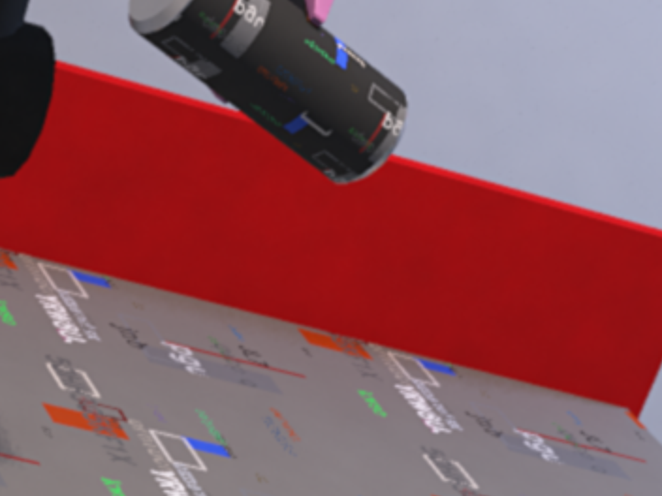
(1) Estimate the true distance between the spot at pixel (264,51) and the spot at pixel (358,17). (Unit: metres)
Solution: 2.93
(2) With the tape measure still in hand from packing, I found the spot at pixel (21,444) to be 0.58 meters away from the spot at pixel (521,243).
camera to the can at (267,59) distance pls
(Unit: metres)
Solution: 1.63
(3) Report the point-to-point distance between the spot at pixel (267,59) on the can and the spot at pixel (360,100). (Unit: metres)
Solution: 0.05
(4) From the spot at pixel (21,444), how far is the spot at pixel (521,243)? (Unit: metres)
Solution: 0.58
